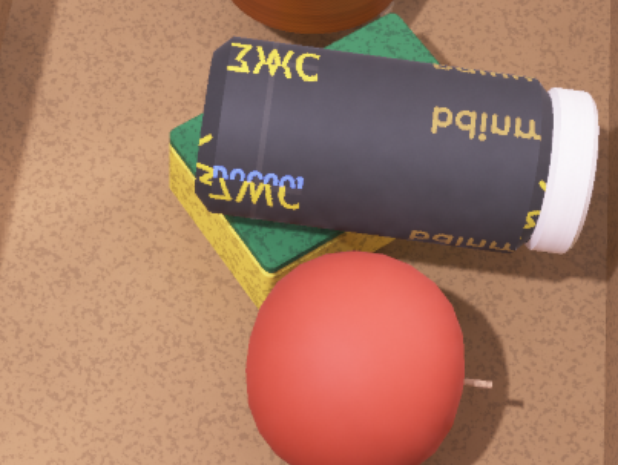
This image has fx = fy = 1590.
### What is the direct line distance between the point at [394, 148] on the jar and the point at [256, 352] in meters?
0.081

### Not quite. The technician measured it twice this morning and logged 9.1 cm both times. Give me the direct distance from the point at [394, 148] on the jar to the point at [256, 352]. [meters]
0.091

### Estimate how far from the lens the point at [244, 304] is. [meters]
0.668

